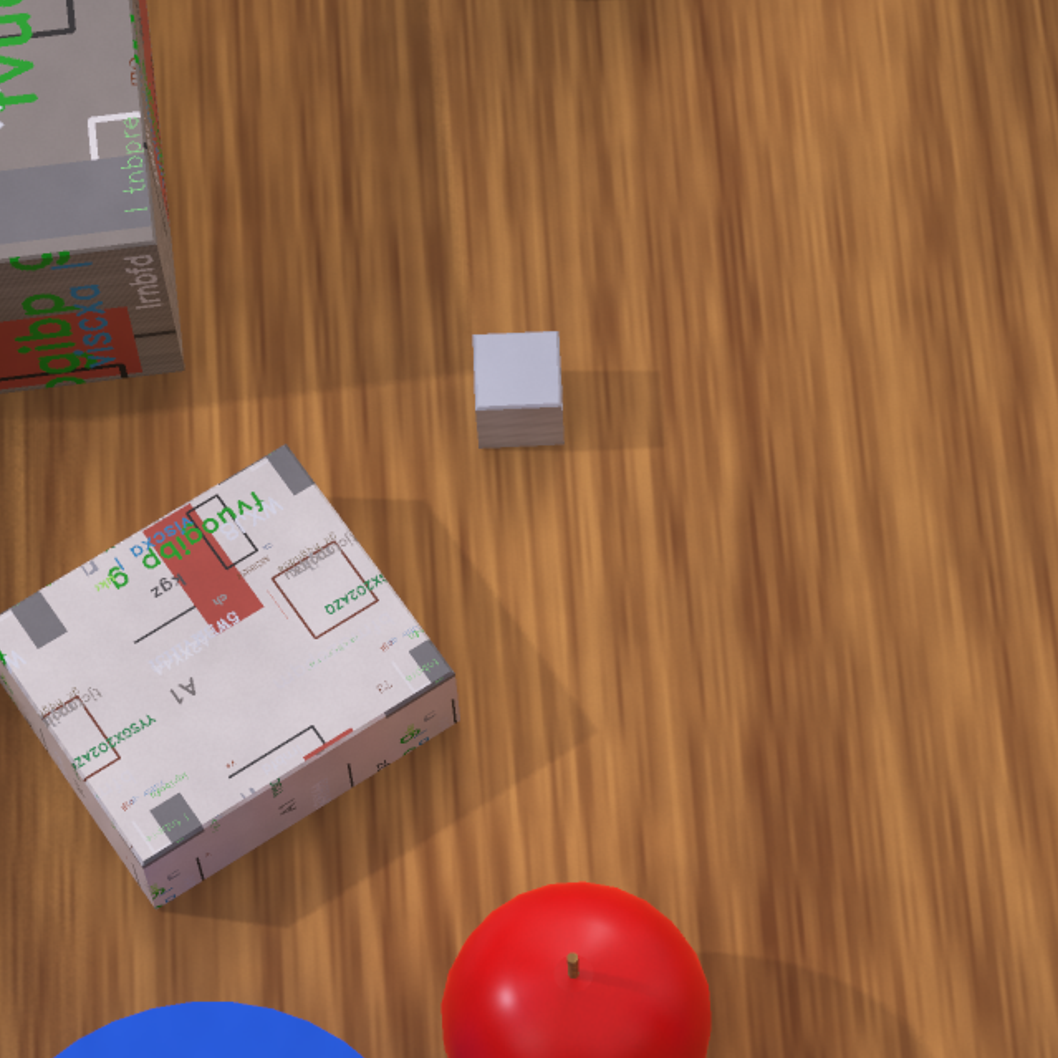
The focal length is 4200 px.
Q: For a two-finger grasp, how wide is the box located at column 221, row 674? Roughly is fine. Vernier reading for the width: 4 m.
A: Roughly 4 in. The 4 m figure must have the wrong number or unit.
